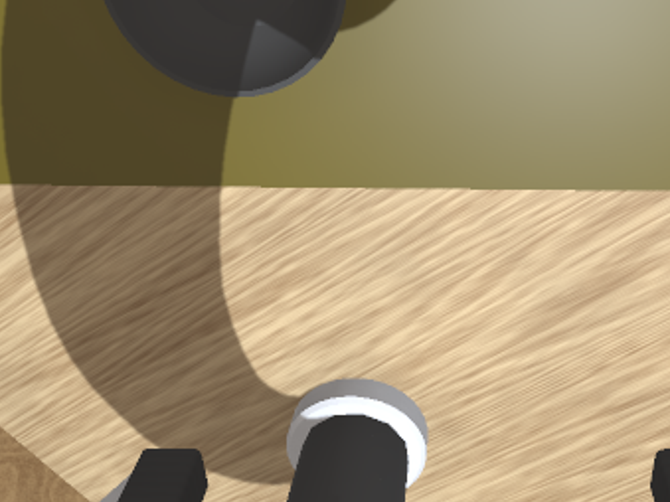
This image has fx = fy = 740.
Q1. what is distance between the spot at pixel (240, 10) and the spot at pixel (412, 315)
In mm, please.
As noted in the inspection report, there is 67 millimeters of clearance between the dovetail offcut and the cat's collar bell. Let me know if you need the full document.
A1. 197 millimeters

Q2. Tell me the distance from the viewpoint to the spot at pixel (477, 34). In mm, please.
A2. 352 millimeters

